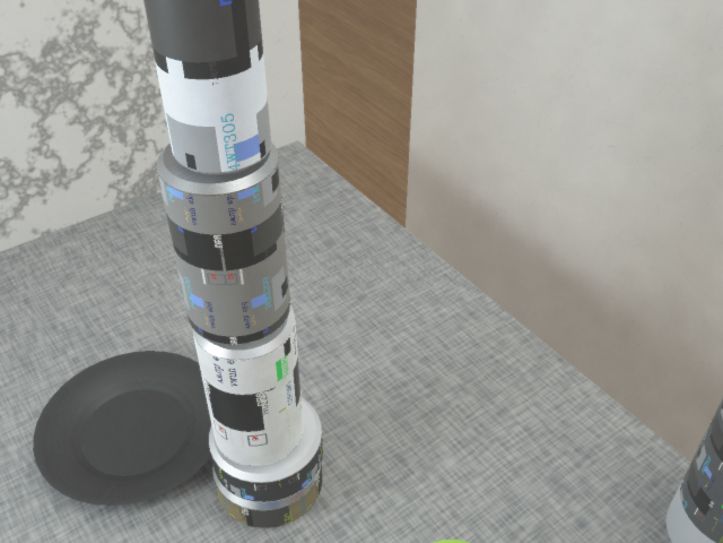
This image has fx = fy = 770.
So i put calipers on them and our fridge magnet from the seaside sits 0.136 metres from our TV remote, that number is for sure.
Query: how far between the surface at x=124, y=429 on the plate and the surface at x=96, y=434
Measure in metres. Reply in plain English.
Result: About 0.023 metres apart.
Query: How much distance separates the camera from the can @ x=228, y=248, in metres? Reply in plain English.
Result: It's about 0.424 metres away.
